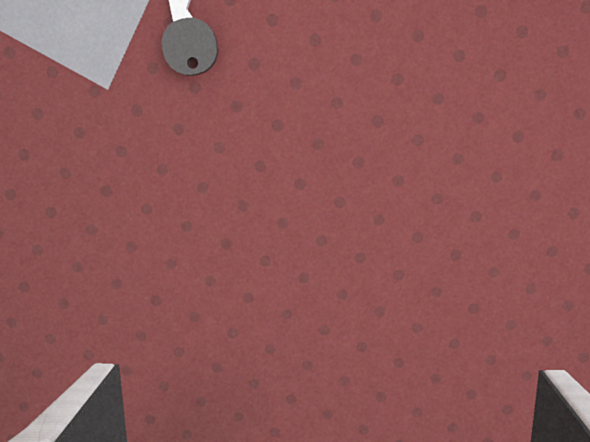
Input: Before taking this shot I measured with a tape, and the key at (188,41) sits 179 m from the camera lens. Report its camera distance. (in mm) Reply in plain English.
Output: 179 m can't be right. It looks like about 179 mm.
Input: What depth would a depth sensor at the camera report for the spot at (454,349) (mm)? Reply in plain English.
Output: 201 mm or so.
